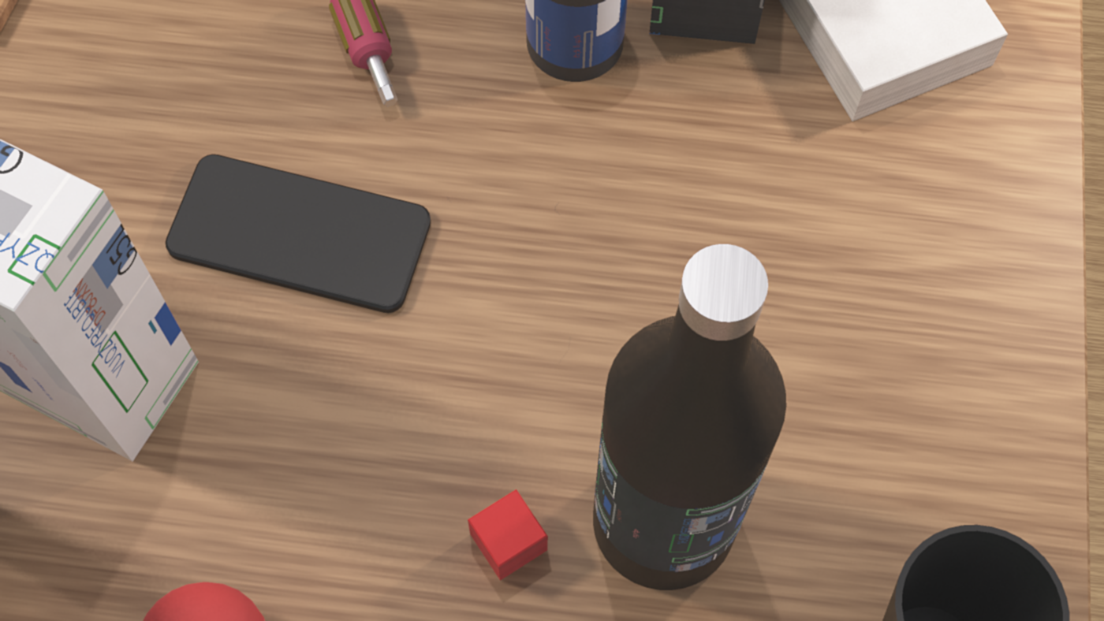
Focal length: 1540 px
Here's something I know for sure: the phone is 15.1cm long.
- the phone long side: 15.1cm
